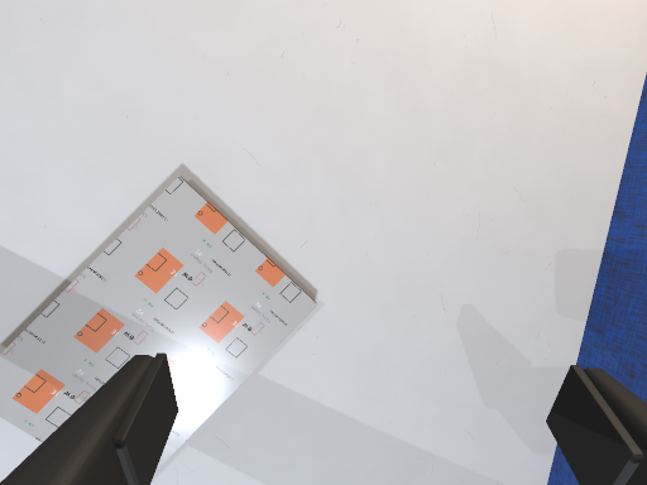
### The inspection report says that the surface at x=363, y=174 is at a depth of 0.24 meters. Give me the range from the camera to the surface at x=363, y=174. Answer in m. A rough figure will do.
0.24 meters

